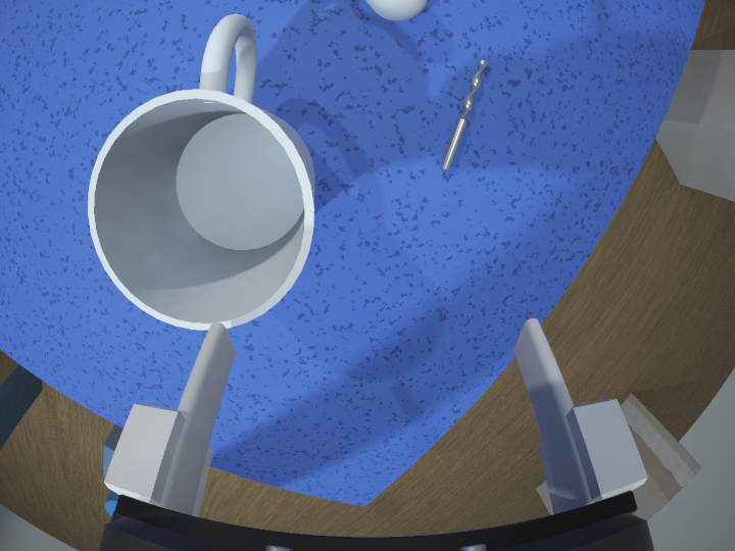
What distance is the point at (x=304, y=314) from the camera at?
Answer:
Around 21.6 centimetres.
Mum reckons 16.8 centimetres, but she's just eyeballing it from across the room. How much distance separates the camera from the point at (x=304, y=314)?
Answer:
Around 21.6 centimetres.
